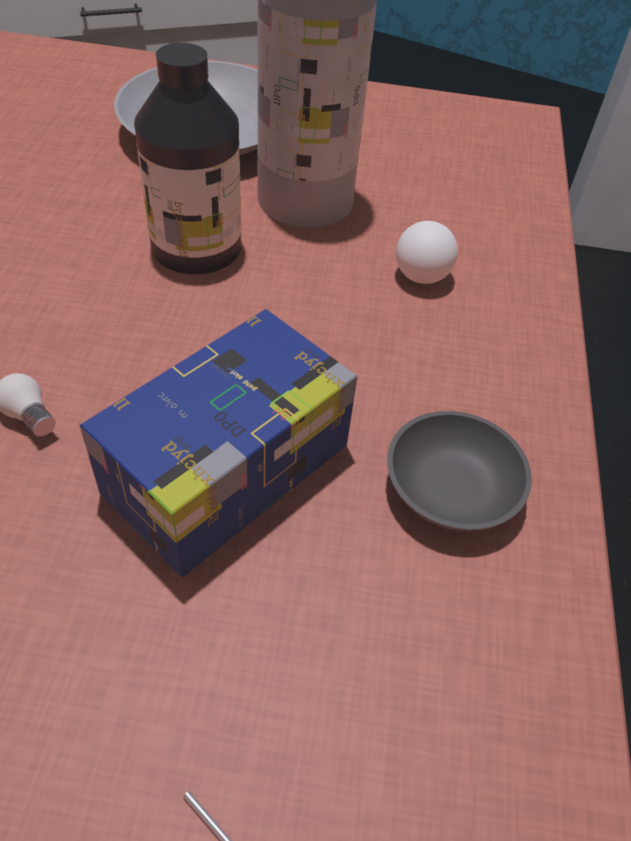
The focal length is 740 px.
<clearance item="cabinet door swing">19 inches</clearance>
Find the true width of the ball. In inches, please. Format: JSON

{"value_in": 1.6}

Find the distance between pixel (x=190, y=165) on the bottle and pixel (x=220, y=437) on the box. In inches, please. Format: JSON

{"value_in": 7.7}

